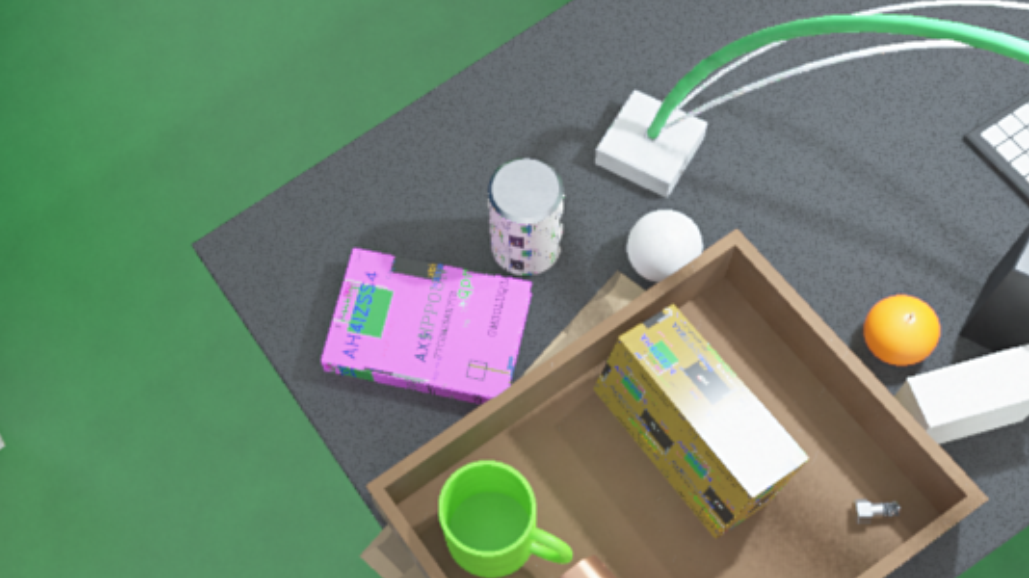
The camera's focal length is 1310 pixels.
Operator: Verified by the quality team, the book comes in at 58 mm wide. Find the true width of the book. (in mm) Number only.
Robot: 58
